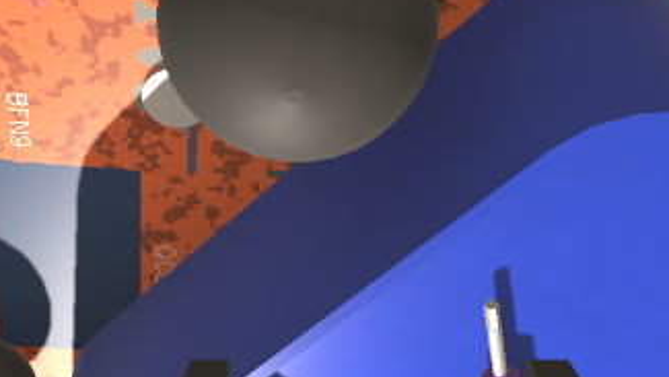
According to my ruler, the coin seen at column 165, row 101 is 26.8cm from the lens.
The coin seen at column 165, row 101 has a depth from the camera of 26.8cm.
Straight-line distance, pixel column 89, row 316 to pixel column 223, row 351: 7.9cm.
